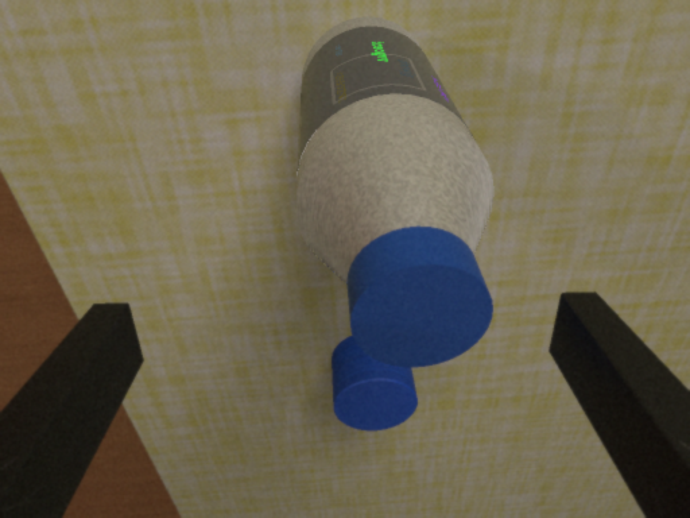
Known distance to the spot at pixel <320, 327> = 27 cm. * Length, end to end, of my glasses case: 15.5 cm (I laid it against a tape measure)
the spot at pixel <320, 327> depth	27 cm
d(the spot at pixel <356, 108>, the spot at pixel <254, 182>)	10.7 cm
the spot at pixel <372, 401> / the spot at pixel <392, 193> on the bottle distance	17.7 cm
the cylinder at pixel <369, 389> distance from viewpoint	25.1 cm
